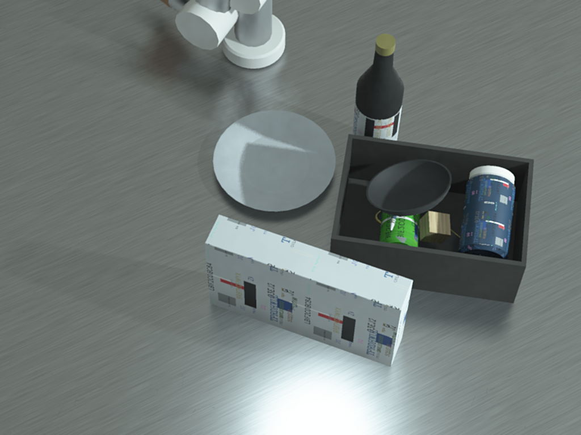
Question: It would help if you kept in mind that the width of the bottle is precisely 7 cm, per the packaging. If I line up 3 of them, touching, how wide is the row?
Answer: 21 cm

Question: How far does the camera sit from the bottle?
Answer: Approximately 191 cm

